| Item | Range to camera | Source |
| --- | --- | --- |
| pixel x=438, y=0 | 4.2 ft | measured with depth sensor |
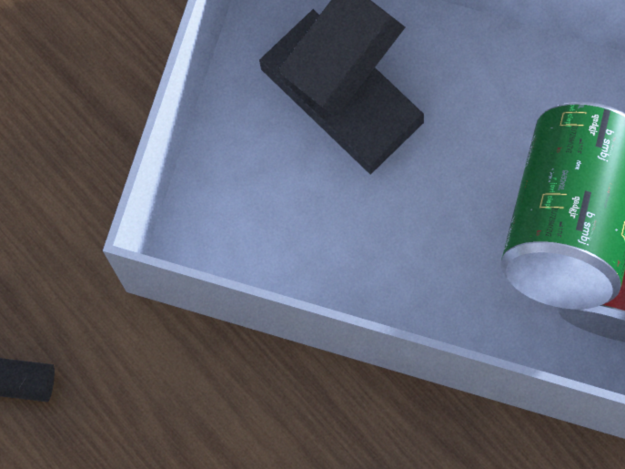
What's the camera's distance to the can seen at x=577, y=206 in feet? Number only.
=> 3.7
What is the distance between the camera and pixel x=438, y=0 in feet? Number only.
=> 4.2
